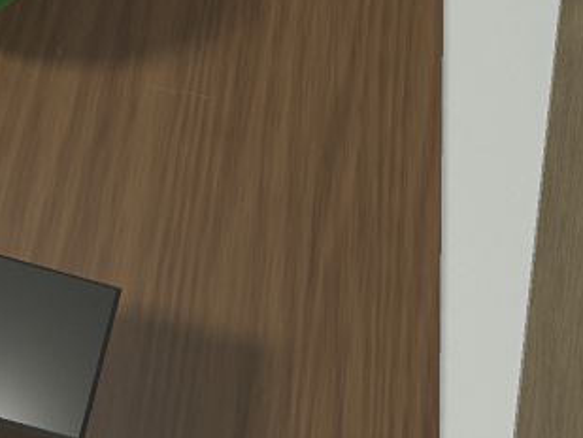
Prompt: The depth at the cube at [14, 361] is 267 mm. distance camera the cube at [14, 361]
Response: 267 mm

